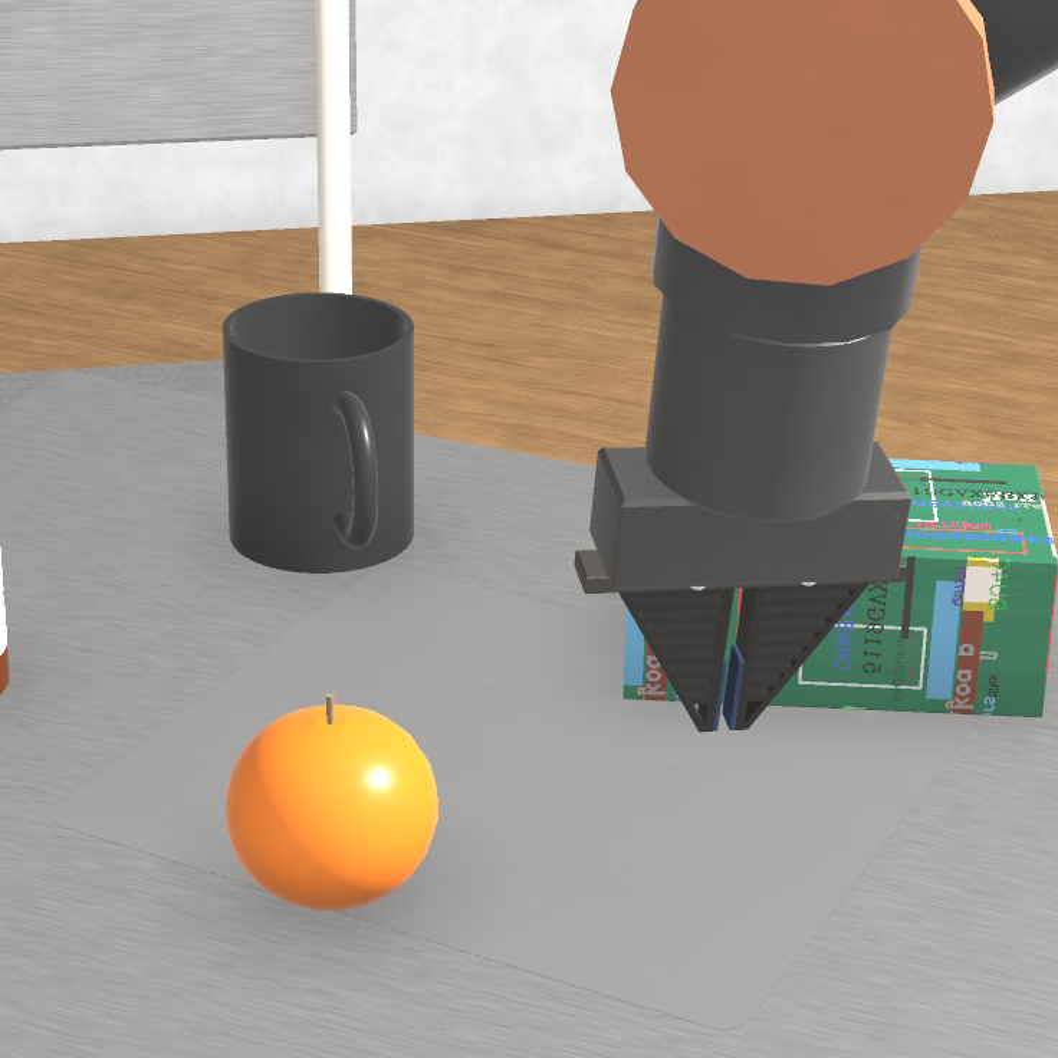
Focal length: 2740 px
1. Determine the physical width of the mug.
~8 centimeters.
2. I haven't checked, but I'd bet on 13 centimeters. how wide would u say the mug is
~8 centimeters.
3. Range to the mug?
~111 centimeters.
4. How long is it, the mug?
~12 centimeters.
